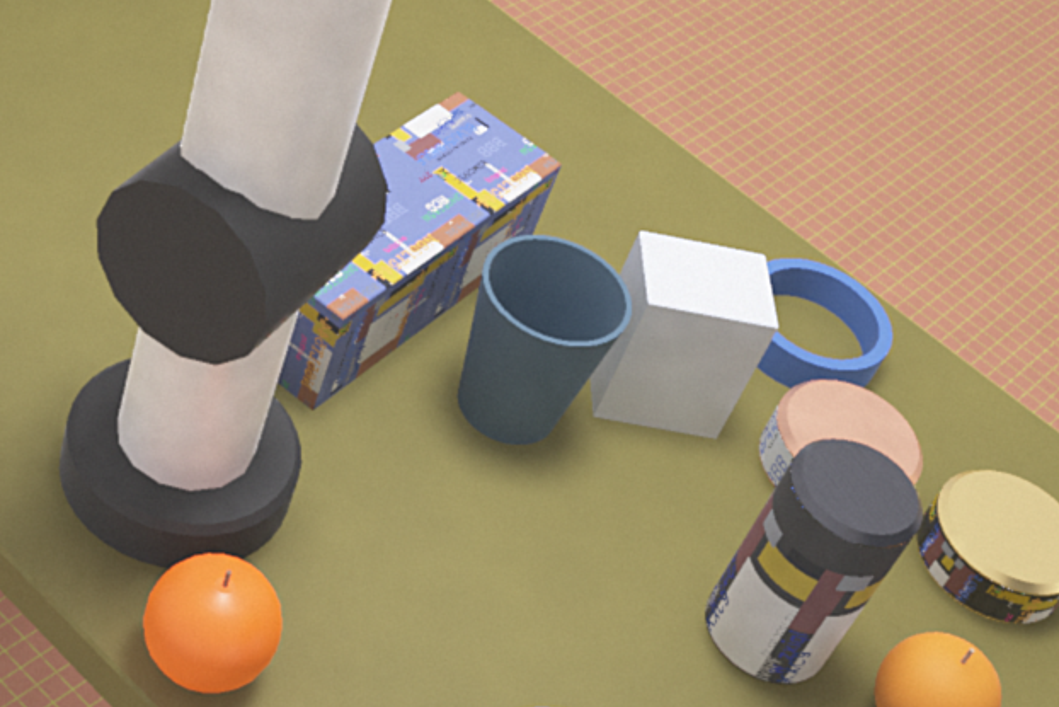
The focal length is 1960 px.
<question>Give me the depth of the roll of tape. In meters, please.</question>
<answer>The camera is 1.195 metres from the roll of tape.</answer>
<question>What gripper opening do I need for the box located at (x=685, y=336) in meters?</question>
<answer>Looks like 0.076 metres.</answer>
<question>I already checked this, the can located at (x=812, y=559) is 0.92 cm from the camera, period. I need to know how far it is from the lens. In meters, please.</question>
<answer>Roughly 0.922 metres. The 0.92 cm figure must have the wrong number or unit.</answer>
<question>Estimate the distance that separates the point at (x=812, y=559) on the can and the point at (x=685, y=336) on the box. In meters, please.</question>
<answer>That's roughly 0.167 metres.</answer>
